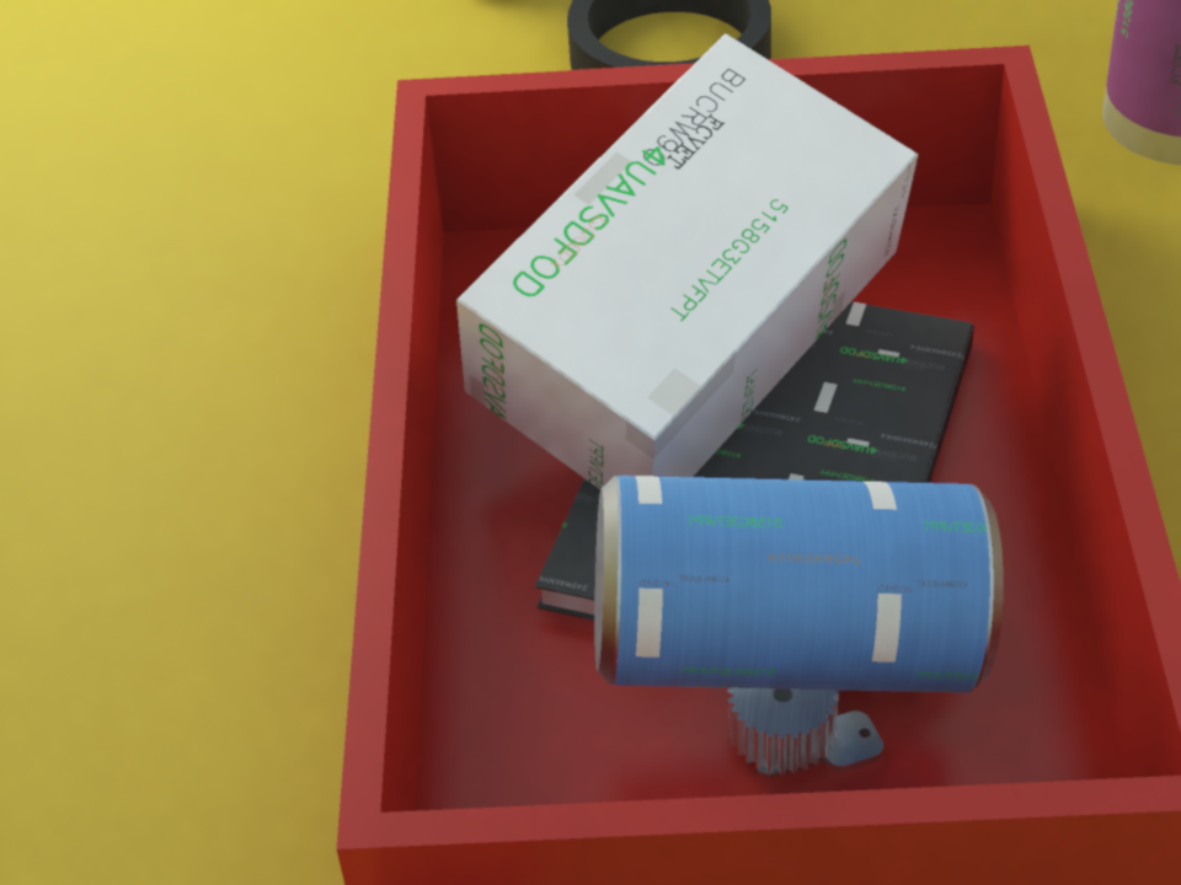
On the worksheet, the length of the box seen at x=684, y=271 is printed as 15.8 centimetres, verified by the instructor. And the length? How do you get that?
Real span ~ 15.8 cm (from the question)
Answer: 15.8 cm
